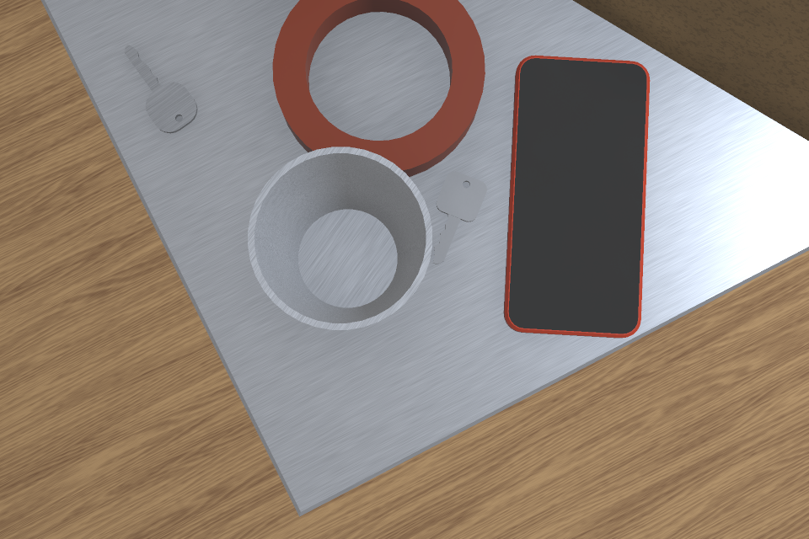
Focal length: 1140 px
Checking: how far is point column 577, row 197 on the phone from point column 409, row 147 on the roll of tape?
9 centimetres
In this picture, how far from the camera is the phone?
60 centimetres
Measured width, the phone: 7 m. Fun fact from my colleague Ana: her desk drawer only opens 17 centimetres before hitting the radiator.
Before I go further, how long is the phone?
15 centimetres
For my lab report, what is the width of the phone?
That 7 m doesn't fit this picture. I'd estimate 7 centimetres.
